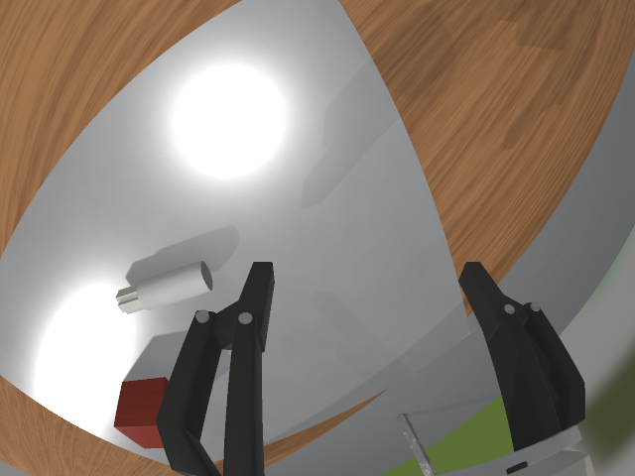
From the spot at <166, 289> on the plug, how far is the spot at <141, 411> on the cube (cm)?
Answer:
10.3
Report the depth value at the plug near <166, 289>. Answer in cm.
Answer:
11.8
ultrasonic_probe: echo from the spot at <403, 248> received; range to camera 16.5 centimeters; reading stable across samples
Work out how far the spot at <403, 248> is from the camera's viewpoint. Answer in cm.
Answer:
16.5
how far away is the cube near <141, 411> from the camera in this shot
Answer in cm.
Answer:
14.4
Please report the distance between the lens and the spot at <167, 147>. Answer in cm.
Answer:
10.6
